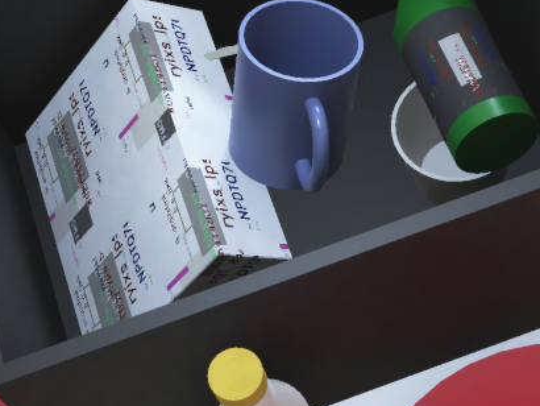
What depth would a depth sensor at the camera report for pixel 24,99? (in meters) In camera coordinates, pixel 24,99 has a depth of 1.075m.
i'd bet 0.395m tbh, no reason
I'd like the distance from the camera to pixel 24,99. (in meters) Pixel 24,99 is at a depth of 1.075m.
